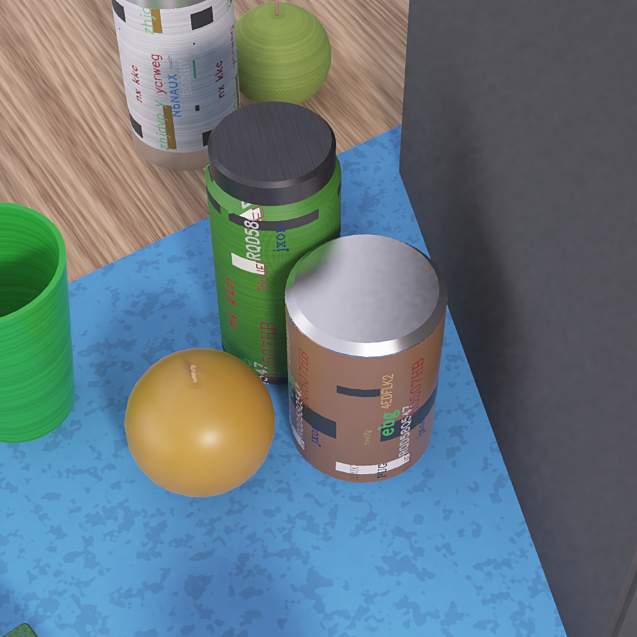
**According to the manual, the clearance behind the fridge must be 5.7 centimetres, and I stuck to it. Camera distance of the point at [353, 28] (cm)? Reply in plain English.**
The camera is 87 centimetres from the point at [353, 28].

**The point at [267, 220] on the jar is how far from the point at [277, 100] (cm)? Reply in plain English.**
About 24 centimetres.

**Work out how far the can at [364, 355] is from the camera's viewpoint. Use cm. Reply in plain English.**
I'd estimate 54.5 centimetres.

